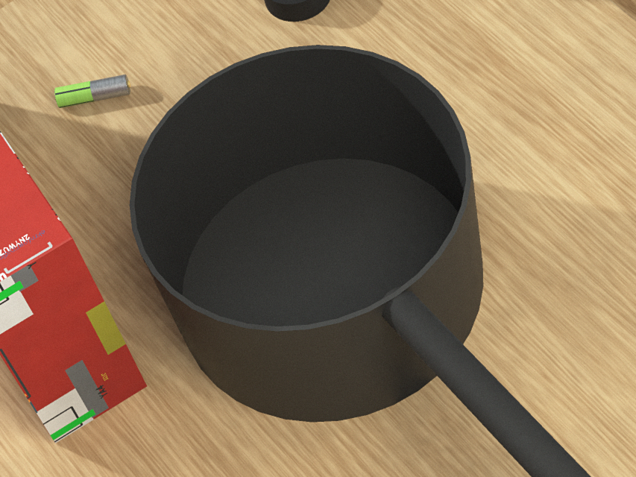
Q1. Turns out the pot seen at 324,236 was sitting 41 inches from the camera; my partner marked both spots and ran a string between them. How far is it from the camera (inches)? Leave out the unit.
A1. 41

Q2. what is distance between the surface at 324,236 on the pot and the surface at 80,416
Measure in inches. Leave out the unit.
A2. 6.8

